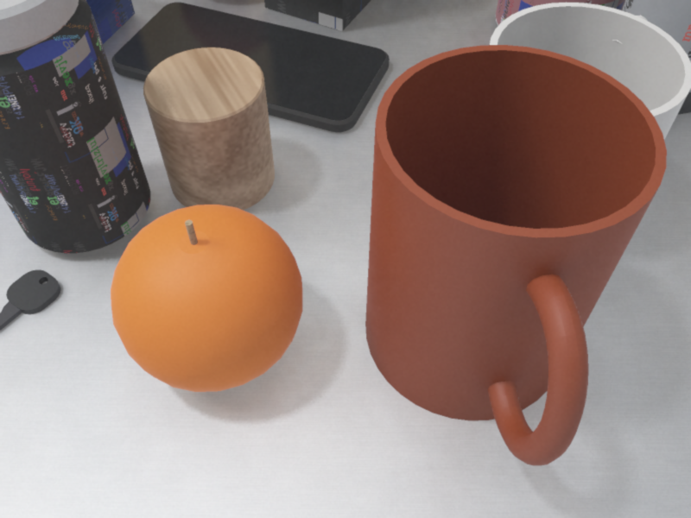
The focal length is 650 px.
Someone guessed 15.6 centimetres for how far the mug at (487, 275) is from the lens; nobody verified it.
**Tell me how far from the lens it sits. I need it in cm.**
Depth: 18.2 centimetres.

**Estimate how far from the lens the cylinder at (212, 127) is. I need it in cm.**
27.5 centimetres or so.

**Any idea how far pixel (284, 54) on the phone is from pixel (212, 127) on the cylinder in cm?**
13 centimetres or so.

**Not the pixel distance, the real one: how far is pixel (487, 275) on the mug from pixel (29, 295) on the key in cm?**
About 20.5 centimetres, straight-line.

